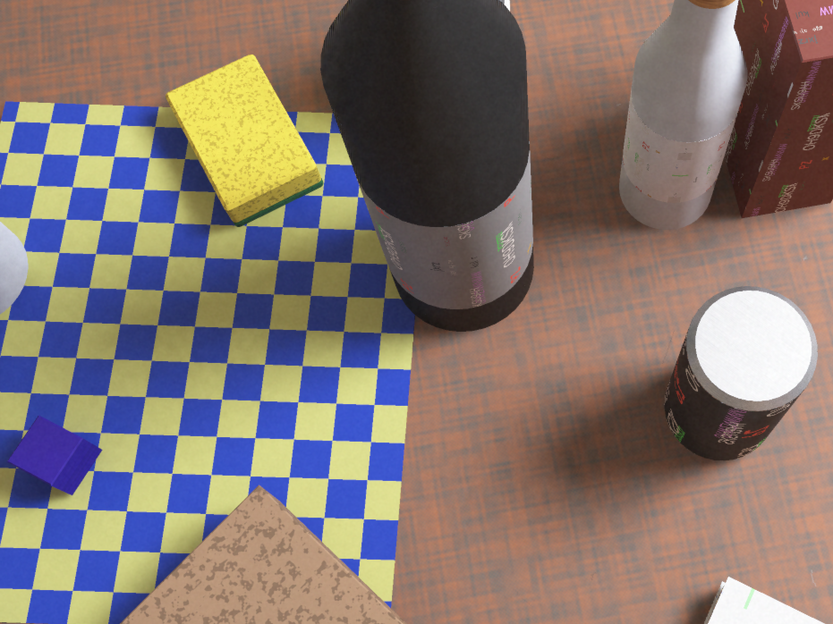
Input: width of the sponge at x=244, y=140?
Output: 61 mm.
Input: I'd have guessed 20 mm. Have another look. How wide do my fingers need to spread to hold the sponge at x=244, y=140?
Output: 61 mm.
